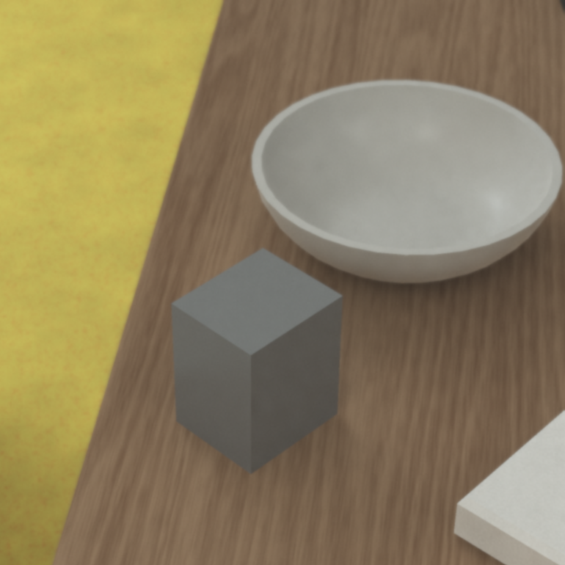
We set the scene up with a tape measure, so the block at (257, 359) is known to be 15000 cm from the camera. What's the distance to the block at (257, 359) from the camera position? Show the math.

15000 cm can't be right, so I'll go by the picture.
Physical size ~ 4.6 cm
Endpoints: (174, 361), (339, 361)
Size in the image = 339 - 174 = 165 px
Focal length ~ 1700 px
Distance from the camera = focal length * physical size / size in the image = 1700 * 4.6 / 165 = 47.4 cm
